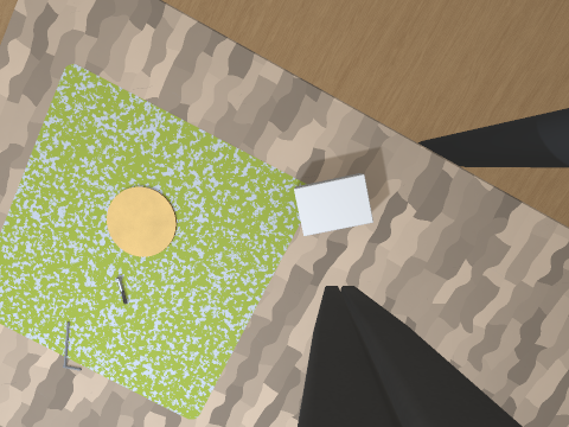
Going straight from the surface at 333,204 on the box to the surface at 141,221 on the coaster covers 9.7 inches.
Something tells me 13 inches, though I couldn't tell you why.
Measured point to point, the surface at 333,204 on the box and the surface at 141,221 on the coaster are 9.7 inches apart.
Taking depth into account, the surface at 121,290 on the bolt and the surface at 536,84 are 53.9 inches apart.
